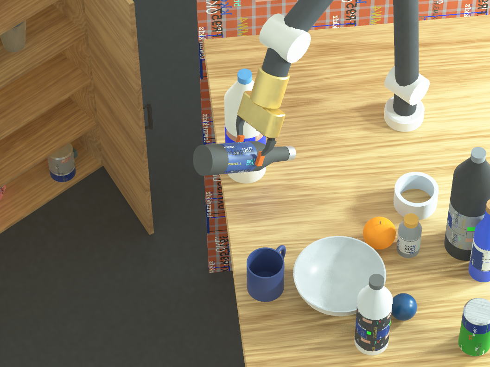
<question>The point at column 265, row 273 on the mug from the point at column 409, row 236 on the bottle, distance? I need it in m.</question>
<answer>0.31 metres</answer>
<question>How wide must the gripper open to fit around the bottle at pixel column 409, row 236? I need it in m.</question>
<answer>0.05 metres</answer>
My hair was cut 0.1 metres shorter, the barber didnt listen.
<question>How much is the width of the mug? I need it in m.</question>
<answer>0.08 metres</answer>
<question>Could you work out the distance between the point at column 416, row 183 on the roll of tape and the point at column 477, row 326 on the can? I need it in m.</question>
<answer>0.45 metres</answer>
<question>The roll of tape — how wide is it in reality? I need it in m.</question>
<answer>0.09 metres</answer>
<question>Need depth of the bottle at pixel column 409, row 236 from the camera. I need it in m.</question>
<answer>3.69 metres</answer>
